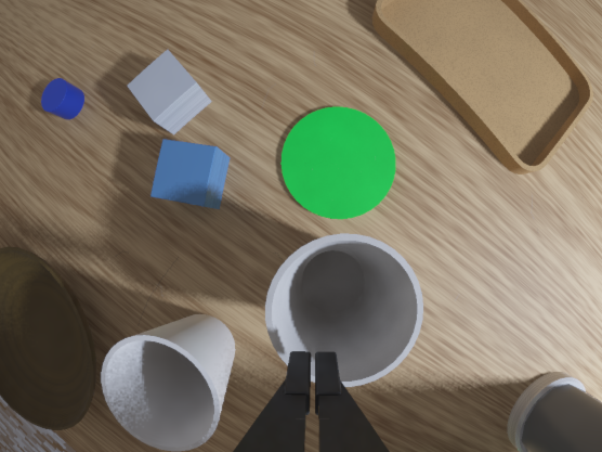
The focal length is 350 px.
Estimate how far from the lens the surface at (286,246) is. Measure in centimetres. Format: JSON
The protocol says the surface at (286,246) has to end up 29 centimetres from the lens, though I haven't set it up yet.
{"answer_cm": 25.9}
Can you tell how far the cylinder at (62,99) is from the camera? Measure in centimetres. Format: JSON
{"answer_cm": 23.7}
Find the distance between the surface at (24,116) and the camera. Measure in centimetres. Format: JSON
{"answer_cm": 26.8}
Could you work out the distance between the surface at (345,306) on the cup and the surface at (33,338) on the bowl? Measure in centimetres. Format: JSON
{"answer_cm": 30.5}
